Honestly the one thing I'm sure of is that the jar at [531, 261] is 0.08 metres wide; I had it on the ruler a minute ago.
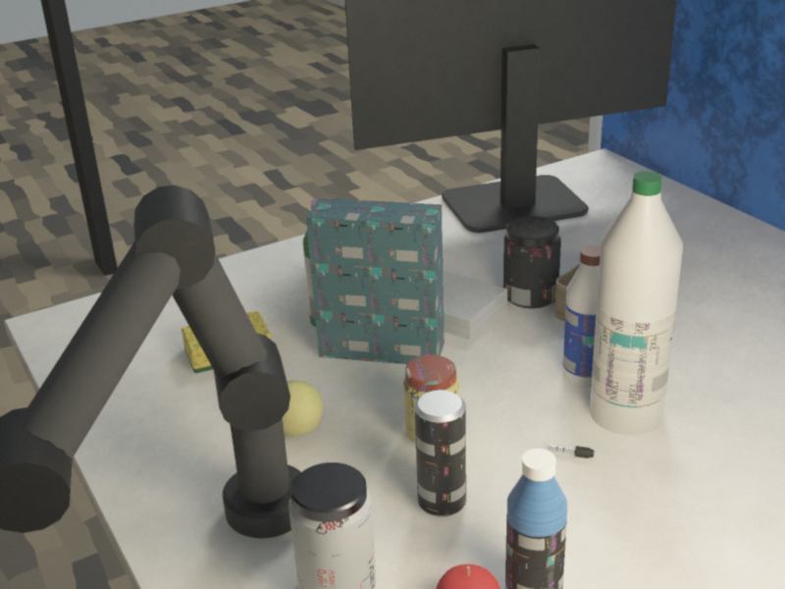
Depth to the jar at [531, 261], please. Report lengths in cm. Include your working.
Real size ≈ 8.0 cm, as given
Endpoints: (503, 262), (559, 262)
Size in the image = 559 - 503 = 56 px
Focal length ≈ 1030 px
Distance from the camera = focal length * real size / size in the image = 1030 * 8.0 / 56 = 147.1 cm
